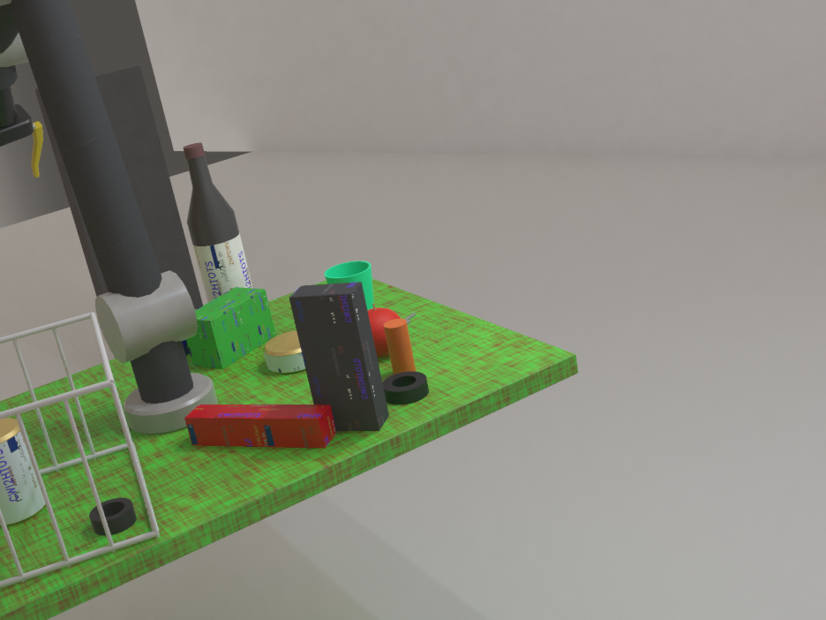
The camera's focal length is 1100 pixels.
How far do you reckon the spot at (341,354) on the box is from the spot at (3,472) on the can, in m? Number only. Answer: 0.41
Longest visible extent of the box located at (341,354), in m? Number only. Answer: 0.19
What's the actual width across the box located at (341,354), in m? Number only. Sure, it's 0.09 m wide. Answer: 0.09
